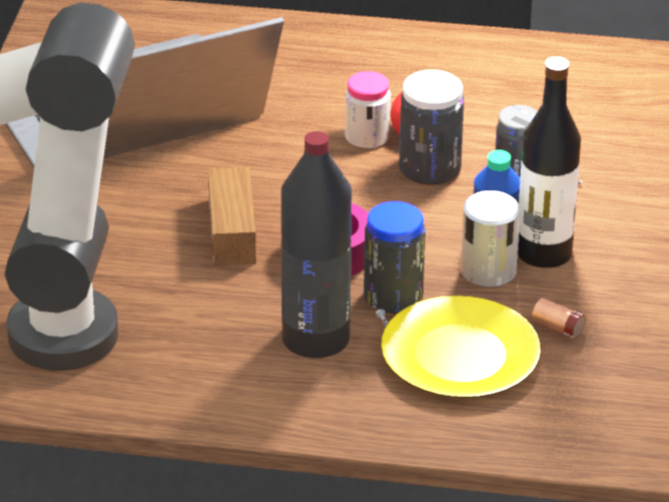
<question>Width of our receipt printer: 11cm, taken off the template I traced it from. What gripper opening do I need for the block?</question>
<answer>6cm</answer>
